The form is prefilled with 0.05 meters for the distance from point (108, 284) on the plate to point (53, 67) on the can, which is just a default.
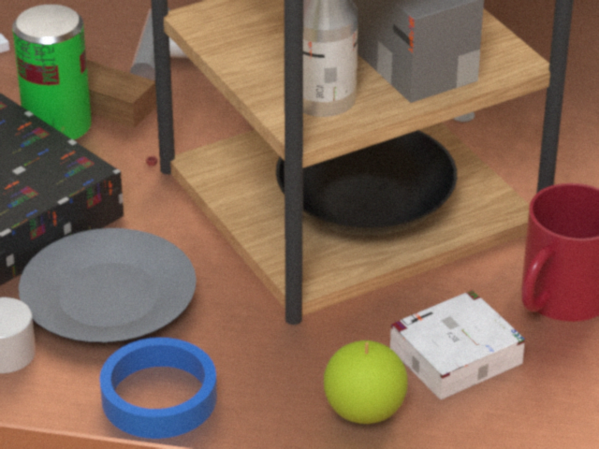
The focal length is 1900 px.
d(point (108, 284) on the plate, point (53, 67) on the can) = 0.24 meters
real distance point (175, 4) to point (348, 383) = 0.67 meters
